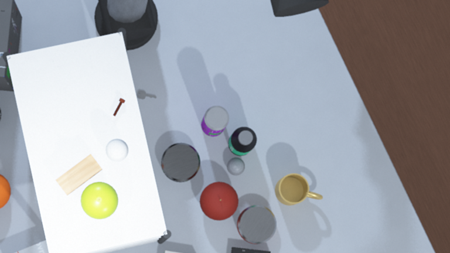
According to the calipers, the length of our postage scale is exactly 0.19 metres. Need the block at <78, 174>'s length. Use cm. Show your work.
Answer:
Depth ≈ 209.9 cm
Edge pixels: (61, 187), (96, 161)
Size in pixels = √((96 − 61)² + (187 − 161)²) = 44 px
Focal length ≈ 1230 px
True size = depth × size in pixels / focal length = 209.9 × 44 / 1230 = 7.5 cm
